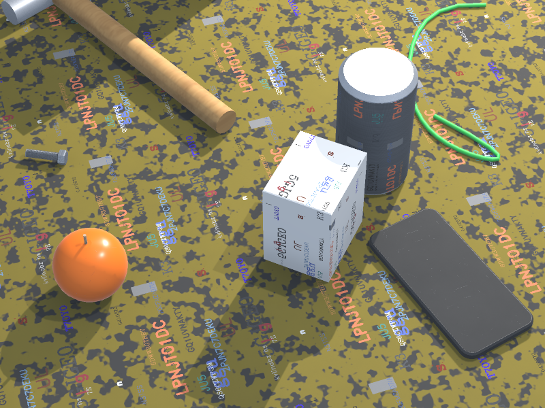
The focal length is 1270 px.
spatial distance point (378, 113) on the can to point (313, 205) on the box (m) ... 0.1
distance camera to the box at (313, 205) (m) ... 1
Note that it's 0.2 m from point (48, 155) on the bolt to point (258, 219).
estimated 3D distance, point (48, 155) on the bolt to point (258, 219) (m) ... 0.2
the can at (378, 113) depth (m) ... 1.03
